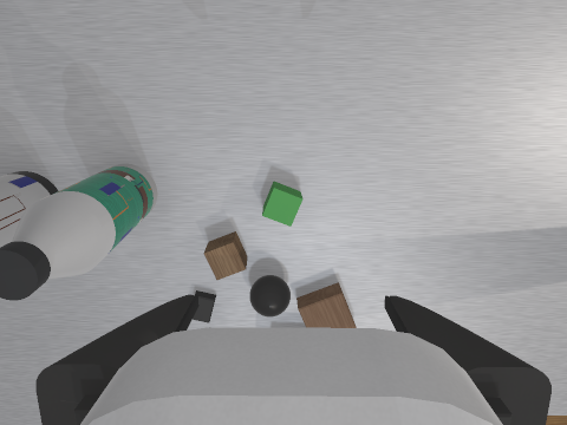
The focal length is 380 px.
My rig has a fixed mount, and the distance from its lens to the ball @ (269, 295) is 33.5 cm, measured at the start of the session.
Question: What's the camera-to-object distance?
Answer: 33.5 cm

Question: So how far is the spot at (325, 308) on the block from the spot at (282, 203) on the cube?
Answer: 11 cm

